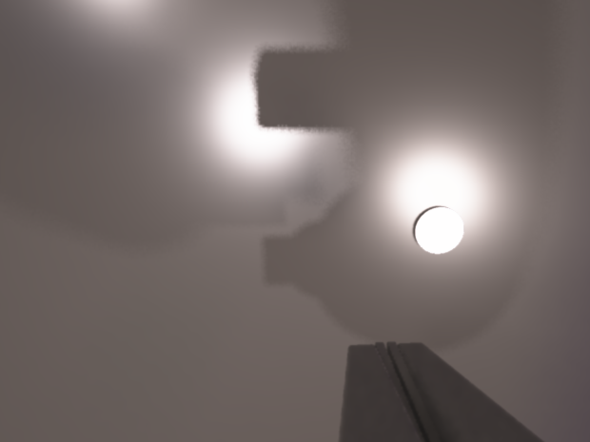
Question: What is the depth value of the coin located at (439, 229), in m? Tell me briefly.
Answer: The camera is separated from the coin located at (439, 229) by 0.17 m.

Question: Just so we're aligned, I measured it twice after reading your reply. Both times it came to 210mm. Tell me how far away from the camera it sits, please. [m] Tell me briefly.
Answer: The camera sees the coin located at (439, 229) at a depth of 0.21 m.

